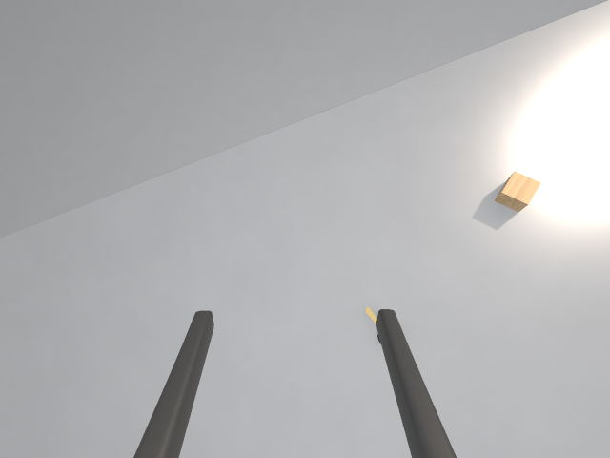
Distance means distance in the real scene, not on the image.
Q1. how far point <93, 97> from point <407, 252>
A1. Approx. 1855 millimeters.

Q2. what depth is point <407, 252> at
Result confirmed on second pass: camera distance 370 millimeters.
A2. 370 millimeters.

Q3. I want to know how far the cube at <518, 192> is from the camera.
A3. Approx. 333 millimeters.

